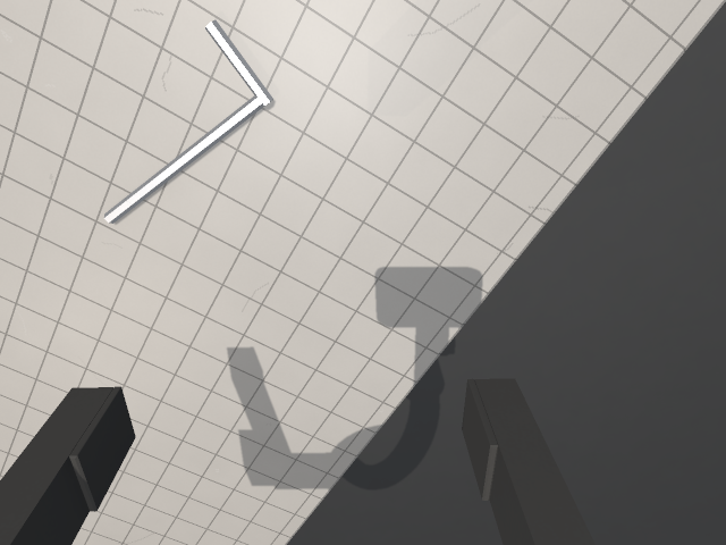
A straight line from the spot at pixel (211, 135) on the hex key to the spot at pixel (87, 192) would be 0.06 metres long.
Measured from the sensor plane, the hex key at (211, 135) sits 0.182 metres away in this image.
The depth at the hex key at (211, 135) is 0.182 metres.
